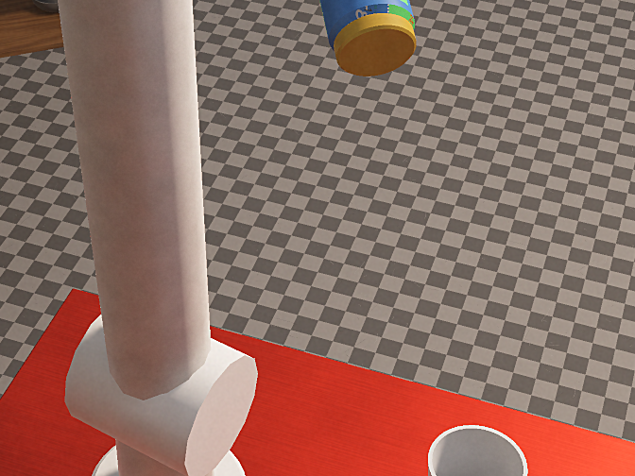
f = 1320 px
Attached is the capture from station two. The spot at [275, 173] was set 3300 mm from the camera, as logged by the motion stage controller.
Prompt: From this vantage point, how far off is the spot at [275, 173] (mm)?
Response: 3300

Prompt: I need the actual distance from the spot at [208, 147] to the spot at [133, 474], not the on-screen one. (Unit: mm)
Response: 2092

